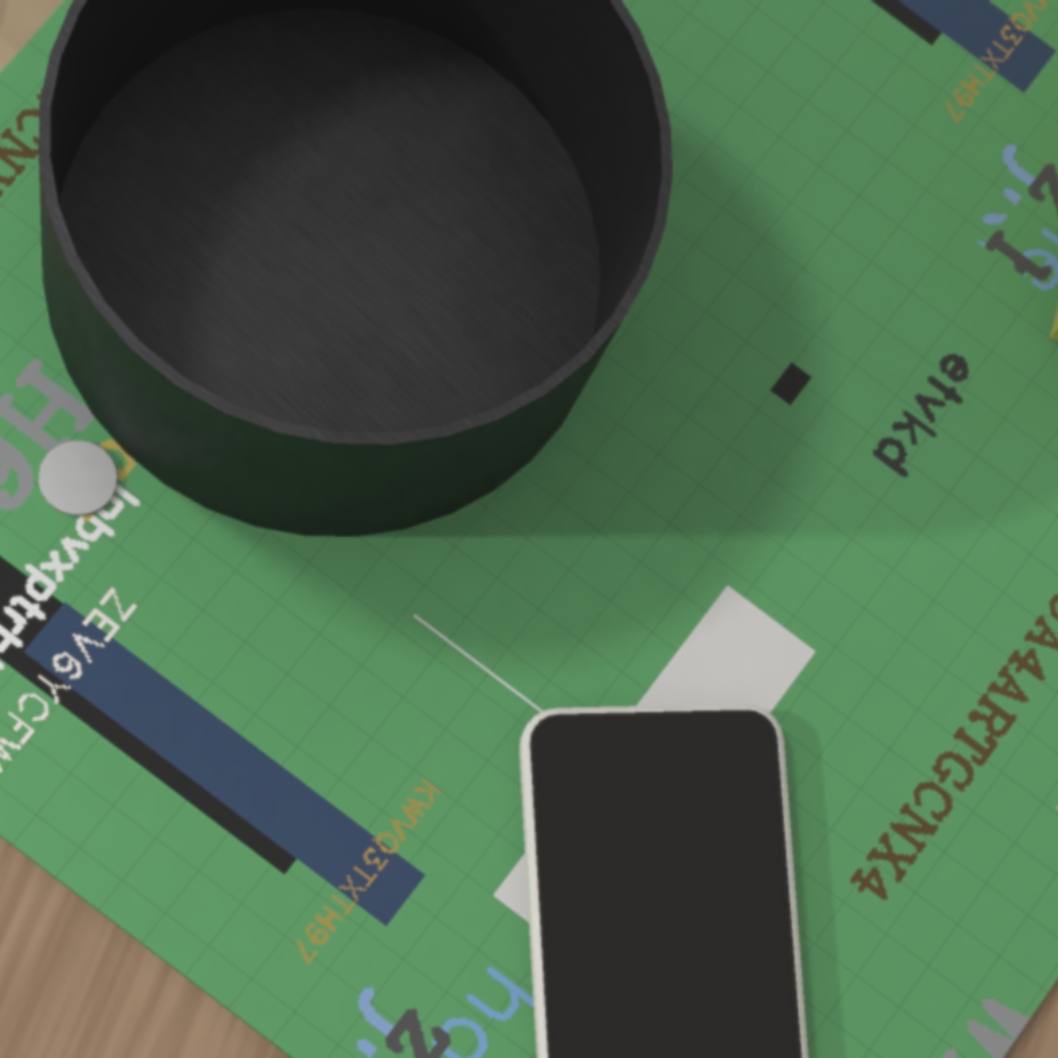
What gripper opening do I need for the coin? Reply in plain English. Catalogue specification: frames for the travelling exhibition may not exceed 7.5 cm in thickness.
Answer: Probably around 2.1 cm.
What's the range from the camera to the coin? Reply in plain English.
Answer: It's about 105.9 cm away.
